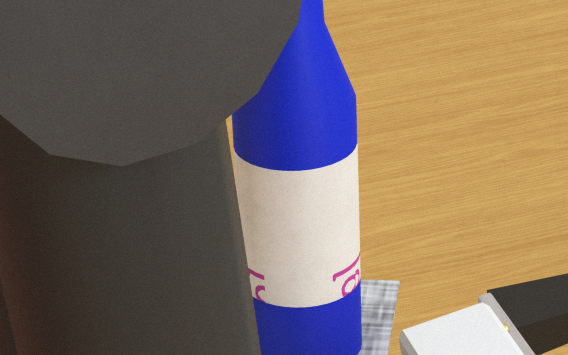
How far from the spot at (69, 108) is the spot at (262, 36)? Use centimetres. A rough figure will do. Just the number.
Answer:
6
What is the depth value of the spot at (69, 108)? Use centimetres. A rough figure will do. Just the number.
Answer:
48
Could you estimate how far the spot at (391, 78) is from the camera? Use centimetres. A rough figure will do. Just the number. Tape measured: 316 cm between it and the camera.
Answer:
316
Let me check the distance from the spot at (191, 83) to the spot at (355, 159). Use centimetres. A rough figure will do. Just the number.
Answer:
41
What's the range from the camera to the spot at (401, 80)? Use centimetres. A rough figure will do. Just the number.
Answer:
315
